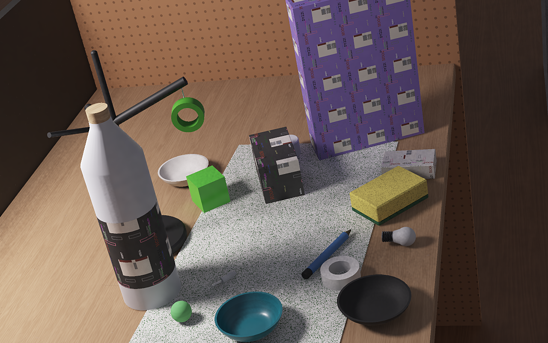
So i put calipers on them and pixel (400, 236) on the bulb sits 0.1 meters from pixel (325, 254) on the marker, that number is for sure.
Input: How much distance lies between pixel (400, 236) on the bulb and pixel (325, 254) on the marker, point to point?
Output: 0.1 meters
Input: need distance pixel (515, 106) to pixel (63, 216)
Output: 1.7 meters
